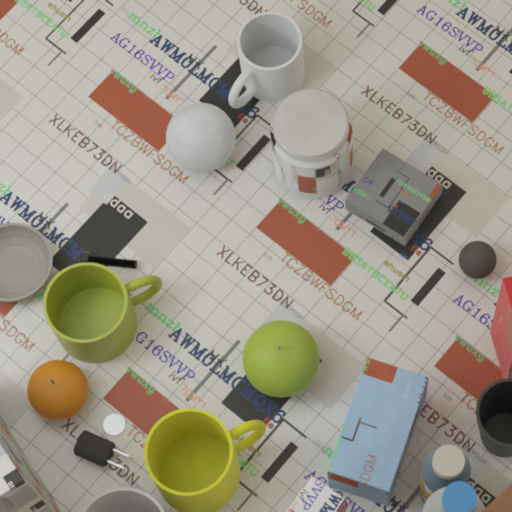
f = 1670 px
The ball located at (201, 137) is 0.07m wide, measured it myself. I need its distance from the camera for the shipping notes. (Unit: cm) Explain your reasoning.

True span = 7.0 cm, as given
Edge pixels: (166, 137), (235, 137)
Apparent span = 235 - 166 = 69 px
Depth = focal length · true span / apparent span = 1670 · 7.0 / 69 = 169.4 cm
